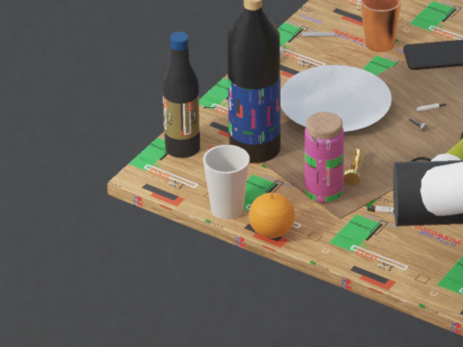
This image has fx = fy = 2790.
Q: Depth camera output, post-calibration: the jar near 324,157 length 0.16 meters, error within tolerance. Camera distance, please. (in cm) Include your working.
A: Real size = 16.0 cm (given)
Opposite edges: (324, 111), (324, 202)
Size in pixels = 202 - 111 = 91 px
Depth = focal length · real size / size in pixels = 2790 · 16.0 / 91 = 490.5 cm
